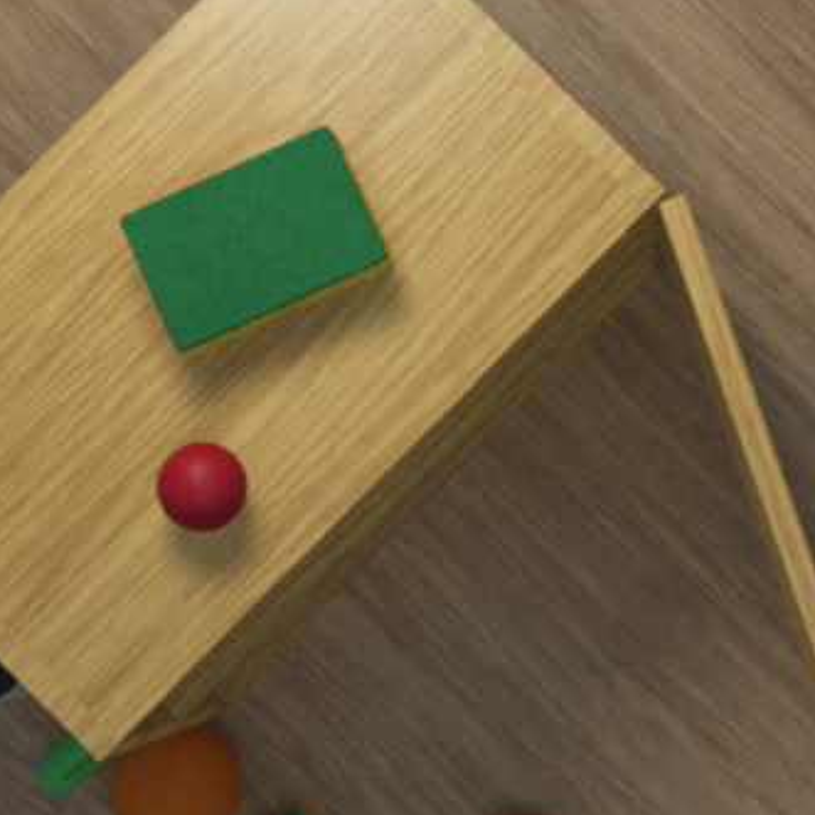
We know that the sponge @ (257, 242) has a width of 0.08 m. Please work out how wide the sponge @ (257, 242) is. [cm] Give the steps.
Actual span = 8.0 cm (from the question)
So the width is 8.0 cm.
